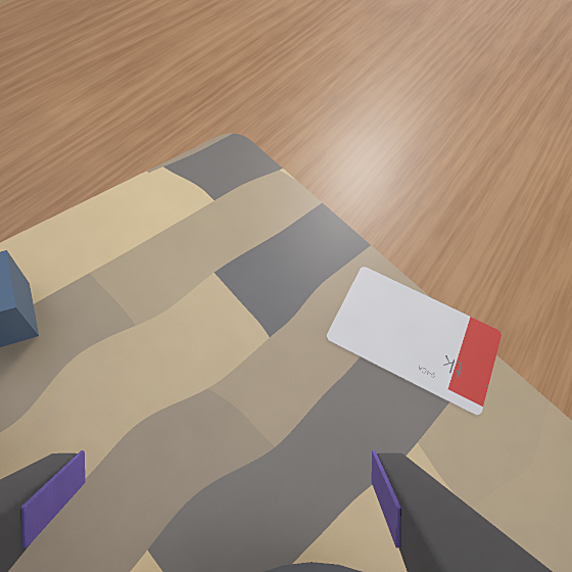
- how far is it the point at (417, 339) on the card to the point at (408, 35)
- 0.31 m
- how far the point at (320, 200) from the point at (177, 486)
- 0.186 m
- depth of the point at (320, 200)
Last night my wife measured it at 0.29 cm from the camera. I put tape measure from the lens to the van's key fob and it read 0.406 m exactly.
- 0.29 cm can't be right. It looks like about 0.293 m.
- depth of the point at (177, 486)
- 0.193 m
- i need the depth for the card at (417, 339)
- 0.244 m
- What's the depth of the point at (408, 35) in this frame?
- 0.412 m
